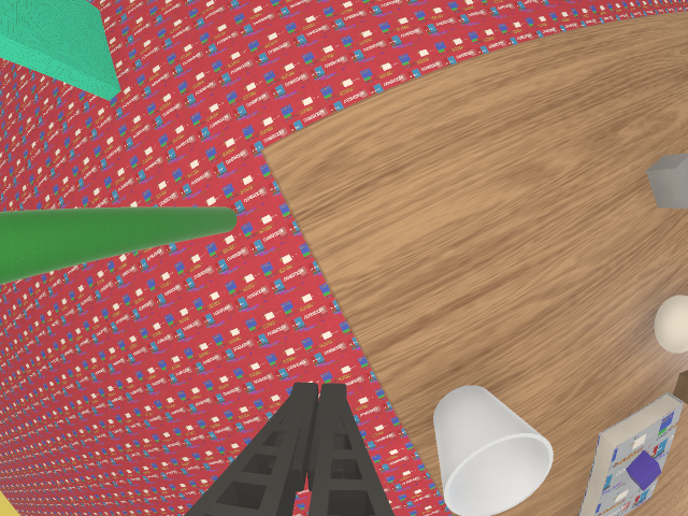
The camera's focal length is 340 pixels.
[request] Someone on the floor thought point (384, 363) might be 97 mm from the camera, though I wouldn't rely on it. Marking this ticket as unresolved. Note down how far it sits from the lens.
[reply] 247 mm.
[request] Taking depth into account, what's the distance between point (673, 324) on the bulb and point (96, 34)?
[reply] 1853 mm.
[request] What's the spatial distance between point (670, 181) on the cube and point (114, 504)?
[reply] 2671 mm.
